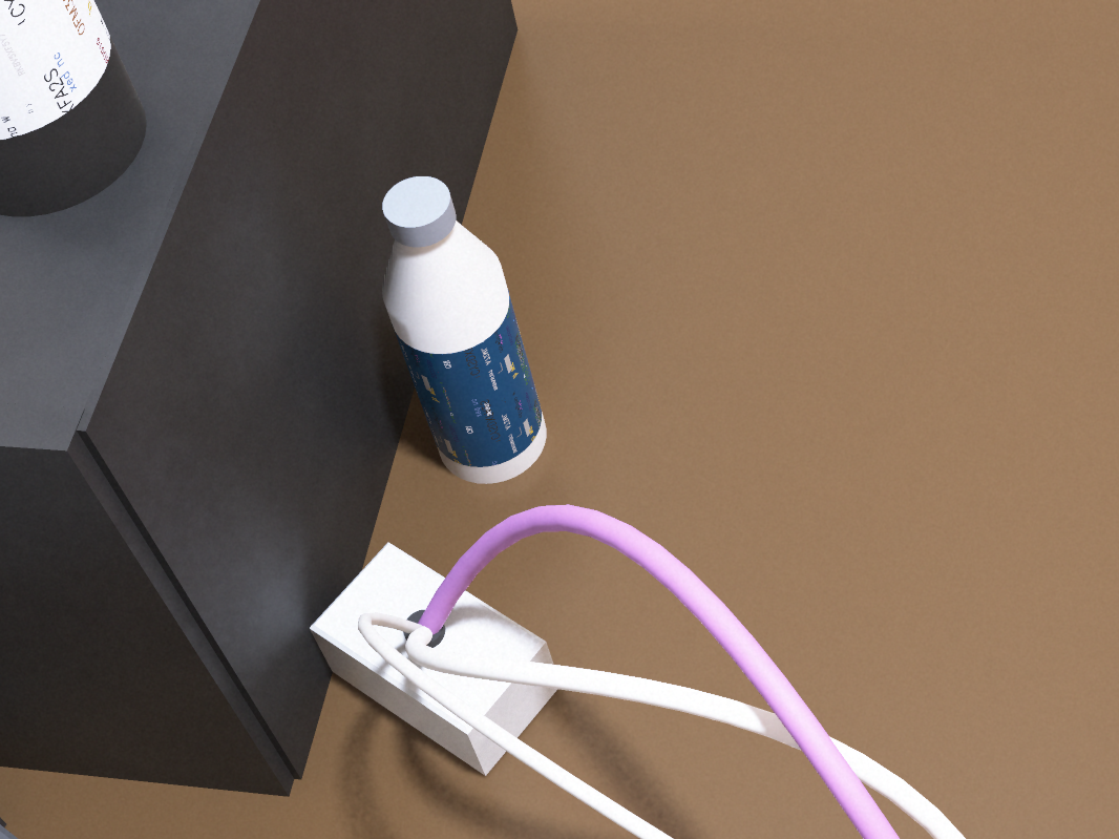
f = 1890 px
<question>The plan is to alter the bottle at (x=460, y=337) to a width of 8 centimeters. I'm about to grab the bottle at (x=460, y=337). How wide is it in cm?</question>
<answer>5.5</answer>
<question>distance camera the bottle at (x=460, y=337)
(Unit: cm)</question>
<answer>85.4</answer>
